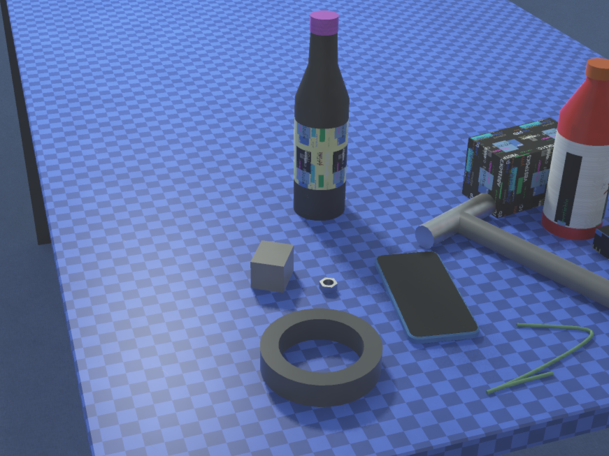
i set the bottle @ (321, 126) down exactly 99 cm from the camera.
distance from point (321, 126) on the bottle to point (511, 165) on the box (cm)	22.1
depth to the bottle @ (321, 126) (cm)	99
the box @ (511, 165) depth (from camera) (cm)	103
